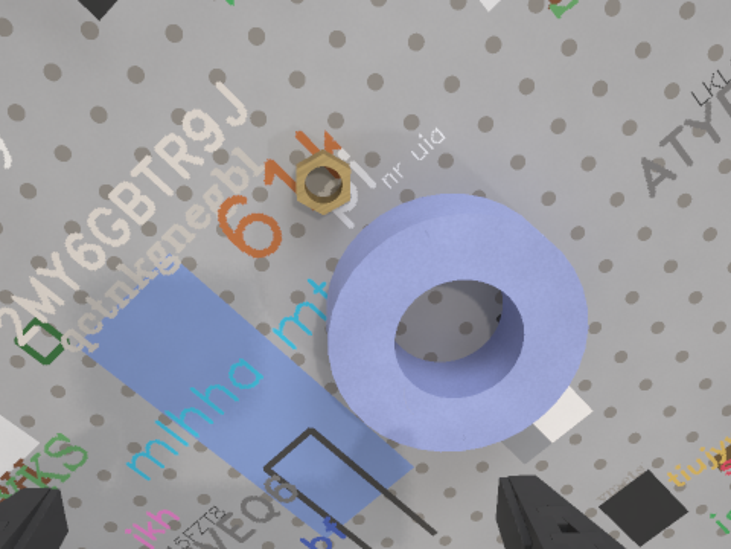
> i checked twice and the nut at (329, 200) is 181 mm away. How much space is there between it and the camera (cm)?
18.1 cm.
